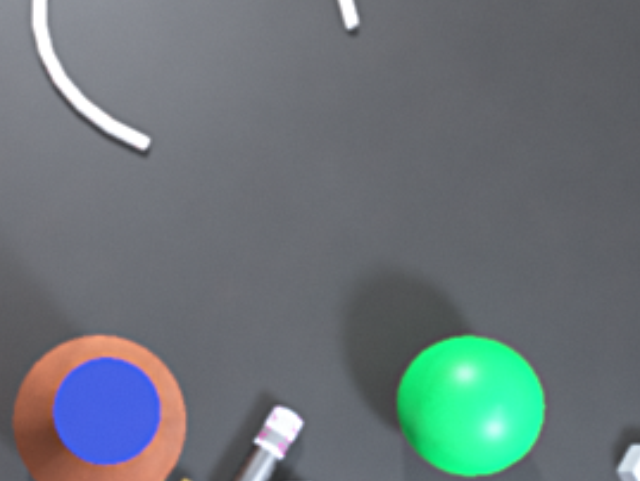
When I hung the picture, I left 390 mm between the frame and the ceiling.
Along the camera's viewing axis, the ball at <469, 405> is 396 mm out.
